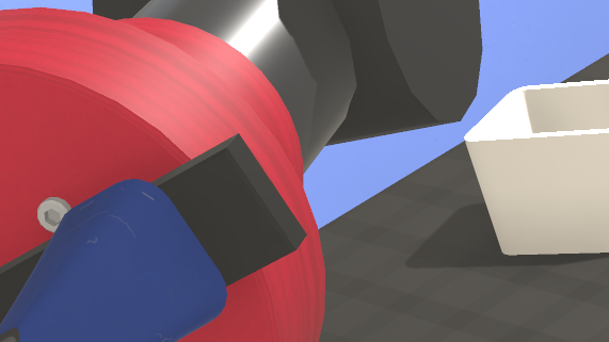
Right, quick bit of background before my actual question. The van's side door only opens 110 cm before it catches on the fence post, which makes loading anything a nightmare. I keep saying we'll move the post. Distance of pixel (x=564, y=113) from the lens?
About 119.9 cm
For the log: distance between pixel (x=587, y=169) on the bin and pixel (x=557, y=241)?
About 4.8 cm
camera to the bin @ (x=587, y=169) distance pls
About 113.6 cm
